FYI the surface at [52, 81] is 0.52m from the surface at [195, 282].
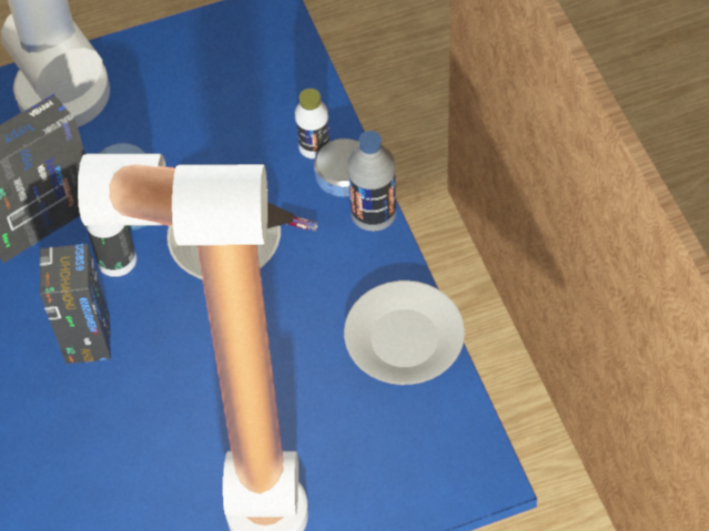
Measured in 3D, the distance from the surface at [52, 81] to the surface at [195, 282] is 0.52m.
